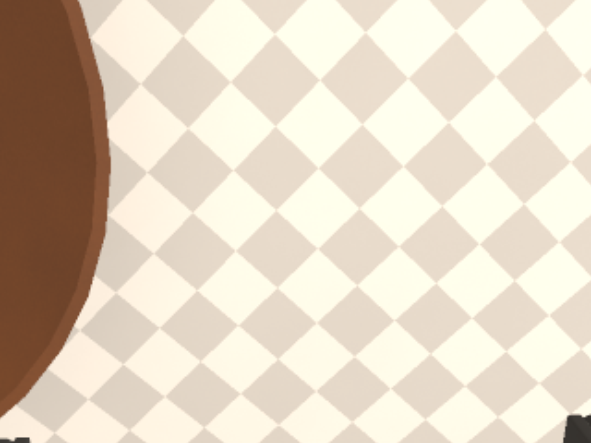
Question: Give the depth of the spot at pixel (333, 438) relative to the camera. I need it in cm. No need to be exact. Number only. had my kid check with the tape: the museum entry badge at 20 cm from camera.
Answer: 19

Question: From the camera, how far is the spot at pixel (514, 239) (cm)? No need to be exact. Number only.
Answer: 18

